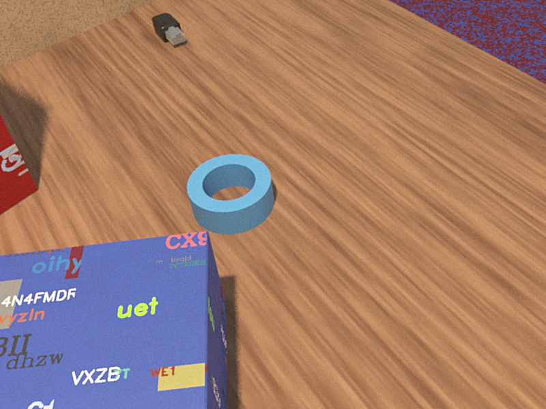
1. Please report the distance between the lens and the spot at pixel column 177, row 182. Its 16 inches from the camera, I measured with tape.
16 inches
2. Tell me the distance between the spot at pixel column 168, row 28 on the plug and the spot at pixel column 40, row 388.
about 14.5 inches
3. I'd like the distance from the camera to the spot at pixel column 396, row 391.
about 11.3 inches
